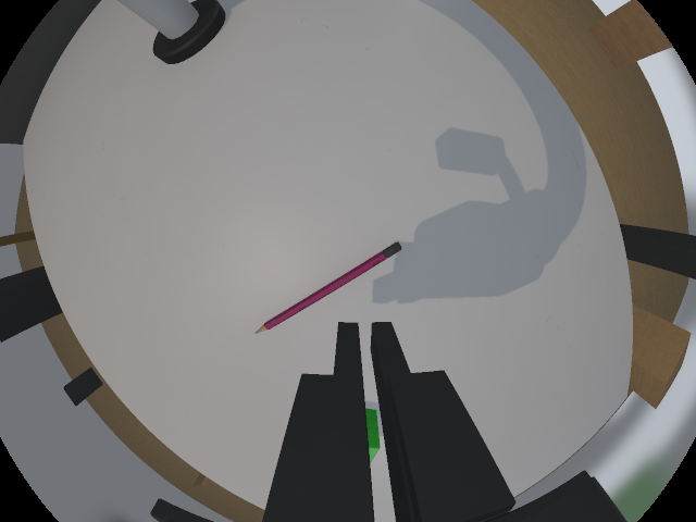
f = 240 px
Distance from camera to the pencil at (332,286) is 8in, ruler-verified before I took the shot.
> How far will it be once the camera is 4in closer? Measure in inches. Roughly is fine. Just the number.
4
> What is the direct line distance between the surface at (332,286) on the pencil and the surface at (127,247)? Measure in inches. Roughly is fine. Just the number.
10
